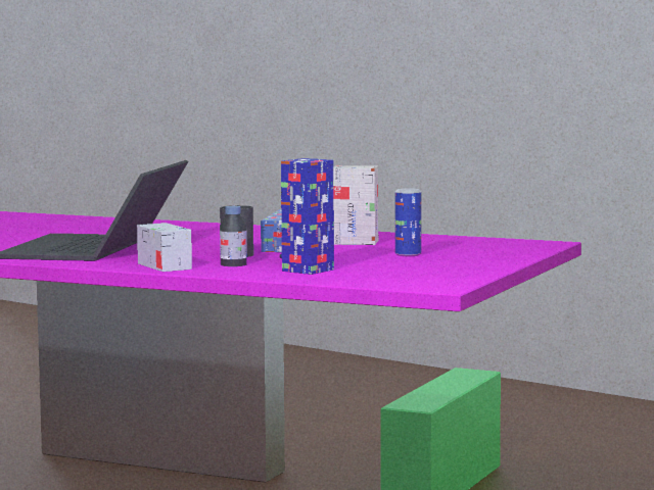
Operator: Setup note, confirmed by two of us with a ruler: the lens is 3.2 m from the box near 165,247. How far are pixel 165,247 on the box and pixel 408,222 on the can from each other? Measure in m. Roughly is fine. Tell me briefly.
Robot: Straight-line distance, pixel 165,247 on the box to pixel 408,222 on the can: 0.5 m.
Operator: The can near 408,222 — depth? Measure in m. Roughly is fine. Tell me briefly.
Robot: Relative to the camera, the can near 408,222 sits at a depth of 3.4 m.
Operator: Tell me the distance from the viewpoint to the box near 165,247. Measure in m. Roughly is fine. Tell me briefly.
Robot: The box near 165,247 has a depth from the camera of 3.2 m.
